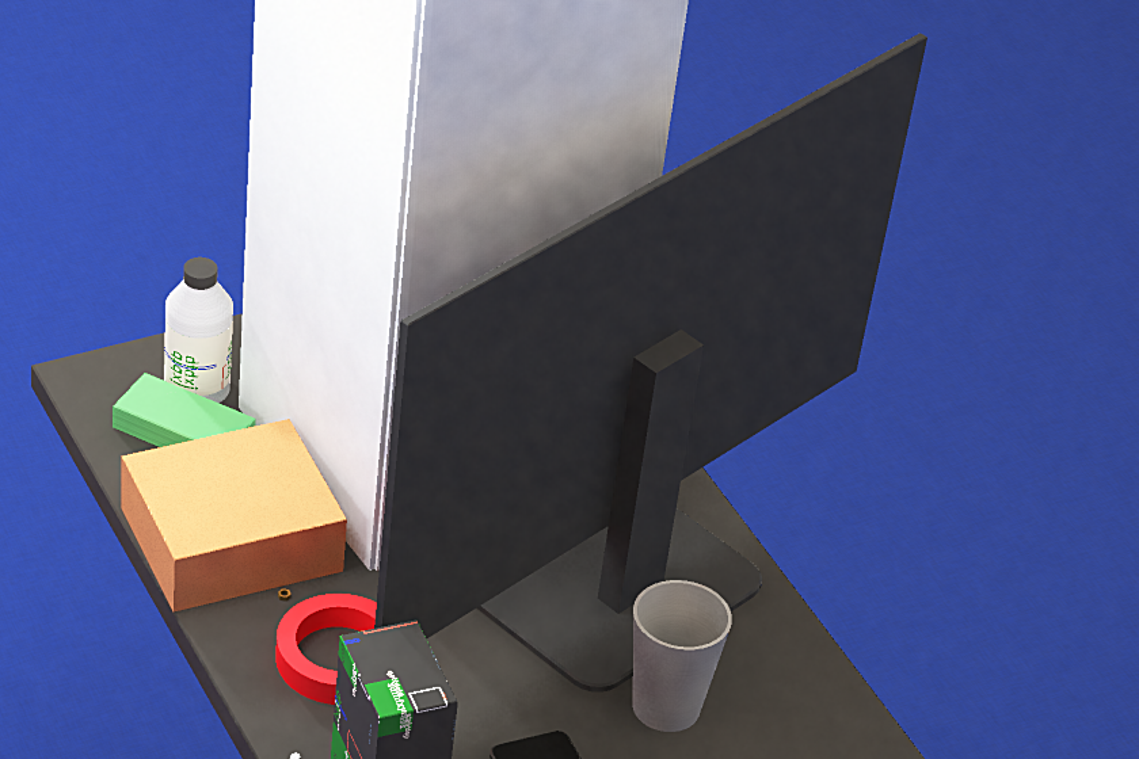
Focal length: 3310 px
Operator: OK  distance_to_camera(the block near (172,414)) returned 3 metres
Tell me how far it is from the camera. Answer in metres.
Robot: It's 3 metres away.
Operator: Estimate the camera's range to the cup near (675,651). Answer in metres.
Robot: It's 2.69 metres away.
